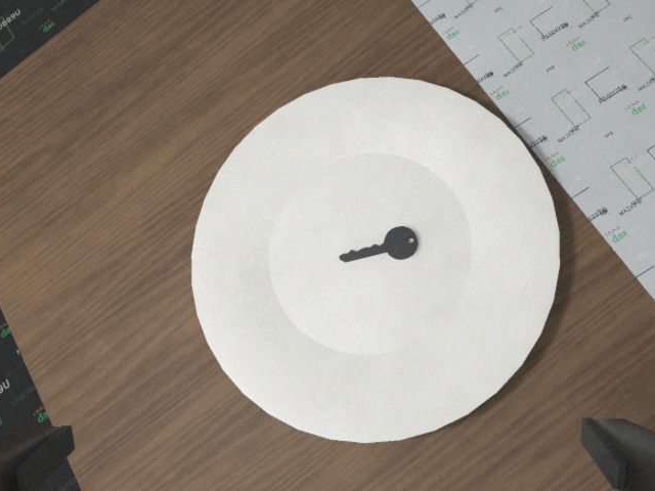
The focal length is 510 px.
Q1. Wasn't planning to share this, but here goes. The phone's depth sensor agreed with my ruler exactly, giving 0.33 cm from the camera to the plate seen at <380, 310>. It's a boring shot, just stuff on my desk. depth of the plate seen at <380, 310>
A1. That 0.33 cm doesn't fit this picture. I'd estimate 0.331 m.

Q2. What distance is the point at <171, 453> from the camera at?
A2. ~0.35 m.

